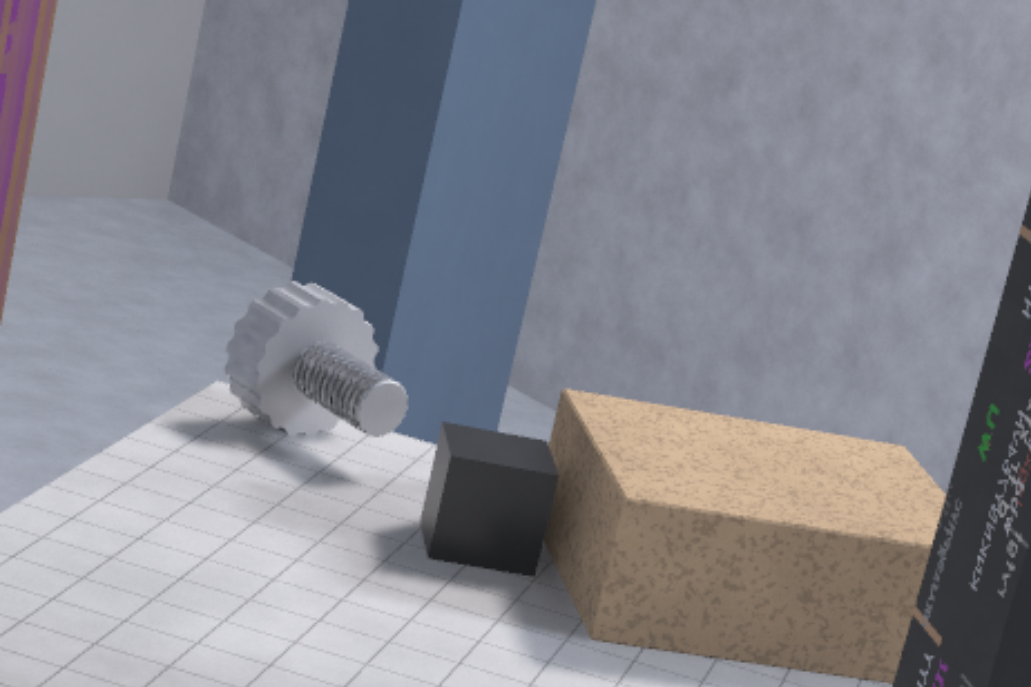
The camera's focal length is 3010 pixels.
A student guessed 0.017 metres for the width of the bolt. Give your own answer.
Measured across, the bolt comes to 0.049 metres.
